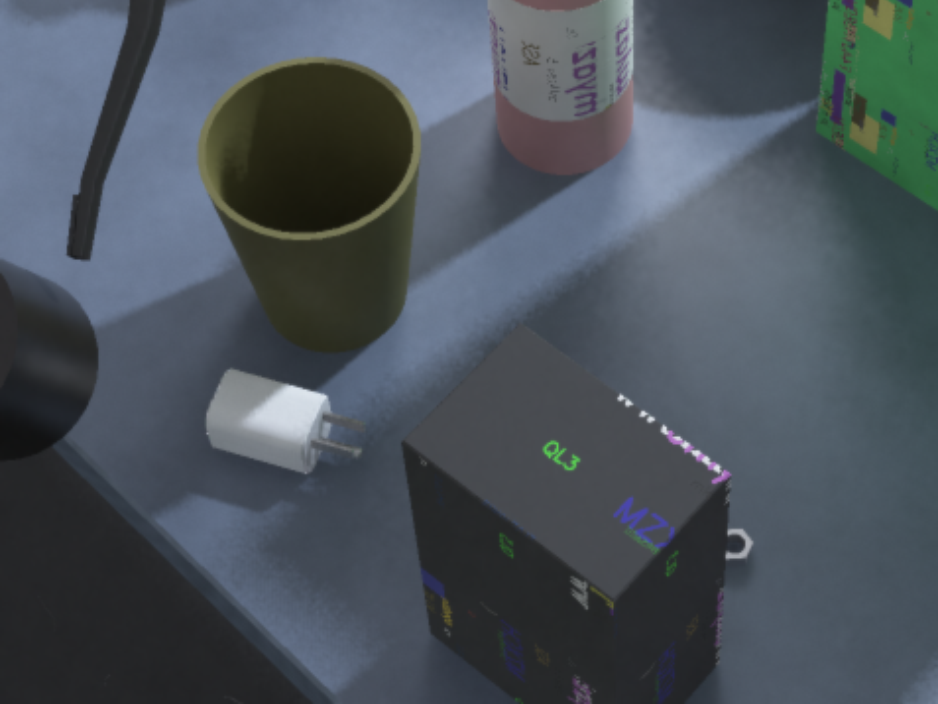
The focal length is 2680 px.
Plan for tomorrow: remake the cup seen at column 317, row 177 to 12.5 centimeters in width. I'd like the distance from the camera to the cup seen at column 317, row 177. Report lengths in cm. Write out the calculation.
Real size: about 8.0 cm
Edge pixels: (234, 244), (420, 155)
Size in pixels = sqrt((420 - 234)^2 + (244 - 155)^2) = 206 px
Depth = focal length * real size / size in pixels = 2680 * 8.0 / 206 = 104.1 cm
